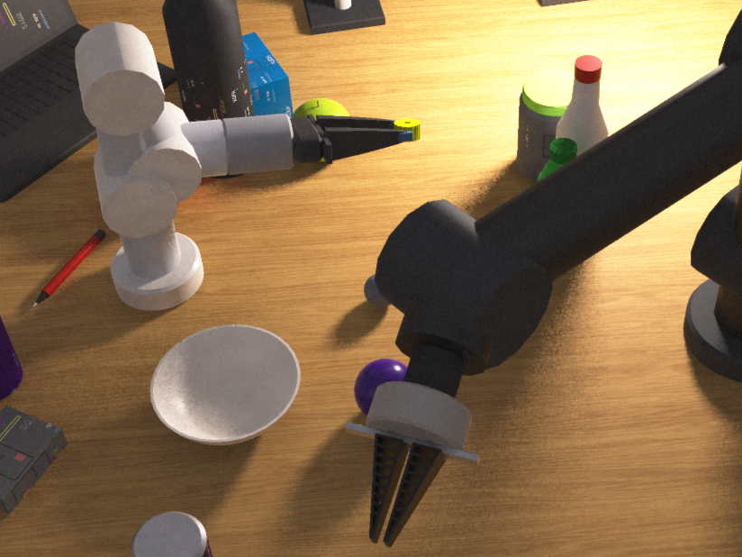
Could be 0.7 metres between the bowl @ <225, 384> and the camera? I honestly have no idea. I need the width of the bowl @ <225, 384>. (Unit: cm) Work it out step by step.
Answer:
Depth ≈ 125.0 cm
Edges: (150, 384), (298, 384)
Size in pixels = 298 - 150 = 148 px
Focal length ≈ 1180 px
Real size = depth * size in pixels / focal length = 125.0 * 148 / 1180 = 15.7 cm
